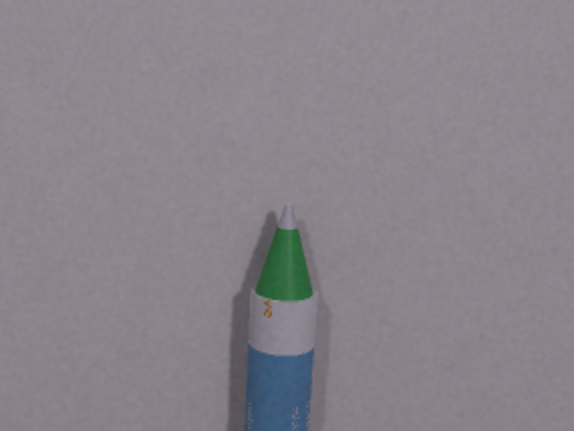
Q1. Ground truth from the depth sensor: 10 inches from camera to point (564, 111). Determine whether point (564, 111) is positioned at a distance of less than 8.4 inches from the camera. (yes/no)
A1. No

